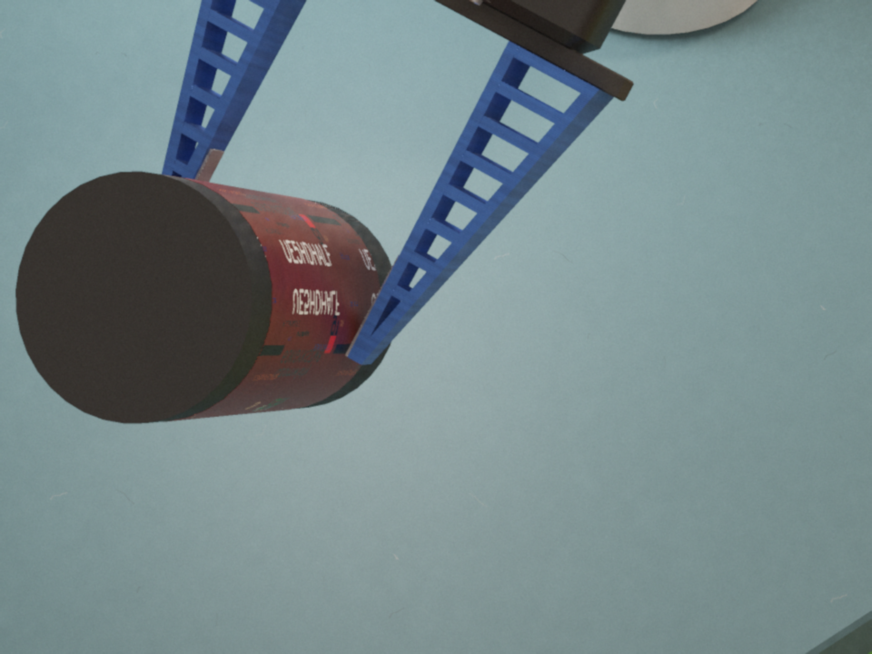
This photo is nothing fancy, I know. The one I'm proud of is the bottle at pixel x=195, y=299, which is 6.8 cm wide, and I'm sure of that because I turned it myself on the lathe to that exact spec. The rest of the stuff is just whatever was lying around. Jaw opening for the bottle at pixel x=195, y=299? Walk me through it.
Actual size ≈ 6.8 cm, as given
There's nothing to calculate: the width is 6.8 cm.
